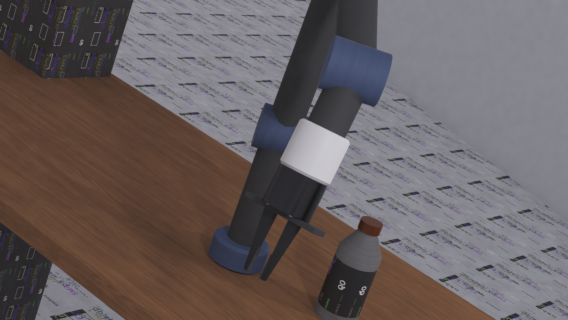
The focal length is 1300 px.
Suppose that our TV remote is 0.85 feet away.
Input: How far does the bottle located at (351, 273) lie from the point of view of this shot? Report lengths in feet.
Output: 5.4 feet
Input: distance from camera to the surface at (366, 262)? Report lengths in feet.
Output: 5.4 feet
